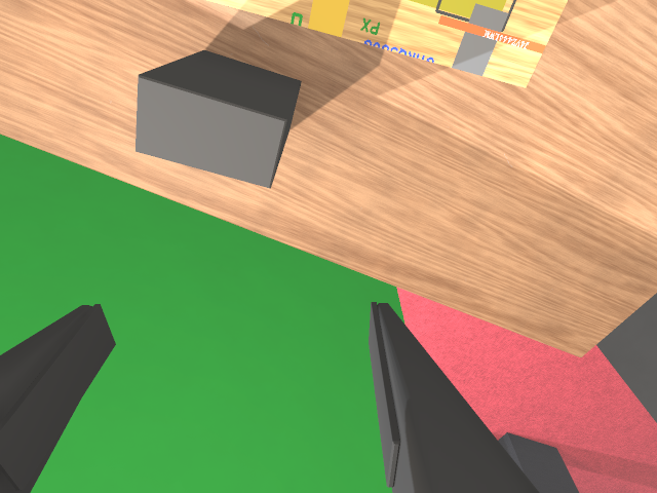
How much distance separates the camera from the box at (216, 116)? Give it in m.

Roughly 0.168 metres

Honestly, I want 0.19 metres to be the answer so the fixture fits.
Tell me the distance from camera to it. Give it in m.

Roughly 0.168 metres

